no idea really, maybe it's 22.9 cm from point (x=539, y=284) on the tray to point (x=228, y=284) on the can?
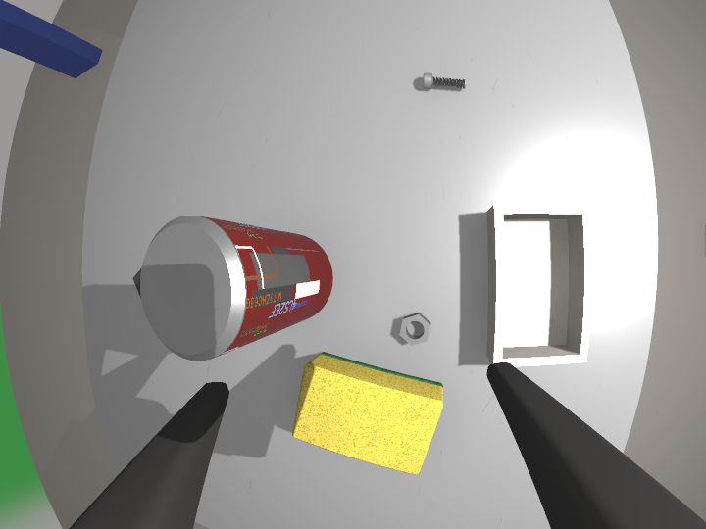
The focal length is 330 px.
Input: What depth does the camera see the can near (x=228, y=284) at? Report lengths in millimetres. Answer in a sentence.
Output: The range from the camera to the can near (x=228, y=284) is 124 mm.
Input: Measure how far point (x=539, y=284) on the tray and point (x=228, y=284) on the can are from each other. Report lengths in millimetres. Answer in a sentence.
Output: A string stretched from point (x=539, y=284) on the tray to point (x=228, y=284) on the can would measure 193 mm.
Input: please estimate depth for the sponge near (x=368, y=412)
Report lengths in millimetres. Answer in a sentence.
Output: Along the camera's viewing axis, the sponge near (x=368, y=412) is 199 mm out.
